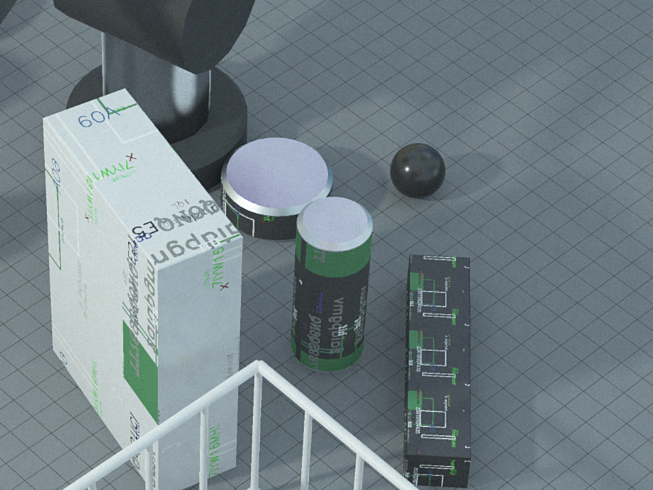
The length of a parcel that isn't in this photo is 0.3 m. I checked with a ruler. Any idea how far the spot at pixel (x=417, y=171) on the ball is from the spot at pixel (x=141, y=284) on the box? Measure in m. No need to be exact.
0.4 m
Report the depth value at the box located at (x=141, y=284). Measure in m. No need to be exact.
1.7 m
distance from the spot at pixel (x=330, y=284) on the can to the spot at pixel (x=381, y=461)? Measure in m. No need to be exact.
0.2 m
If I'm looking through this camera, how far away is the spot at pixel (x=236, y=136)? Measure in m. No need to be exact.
2.1 m
